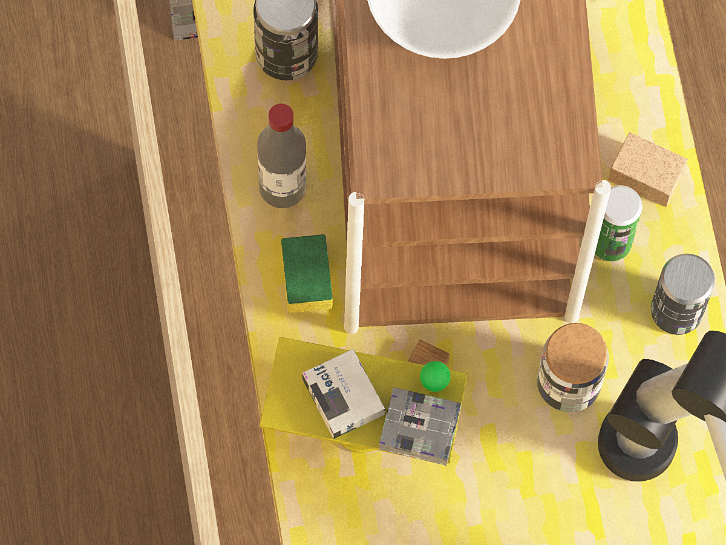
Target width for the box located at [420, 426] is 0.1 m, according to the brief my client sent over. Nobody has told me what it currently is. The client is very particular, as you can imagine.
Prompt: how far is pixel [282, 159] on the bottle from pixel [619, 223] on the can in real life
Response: 0.42 m

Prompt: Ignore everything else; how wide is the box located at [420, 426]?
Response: That'd be about 0.08 m.

